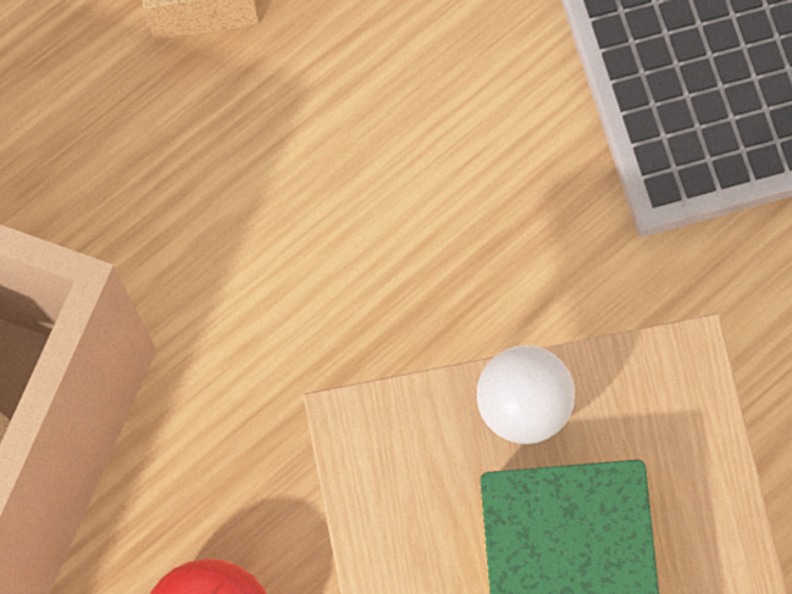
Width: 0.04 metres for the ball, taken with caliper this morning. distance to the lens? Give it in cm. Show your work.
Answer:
Real size: about 4.0 cm (given)
Edges: (477, 394), (574, 394)
Apparent size = 574 - 477 = 97 px
Focal length: about 2060 px
Distance = focal length * real size / apparent size = 2060 * 4.0 / 97 = 84.9 cm
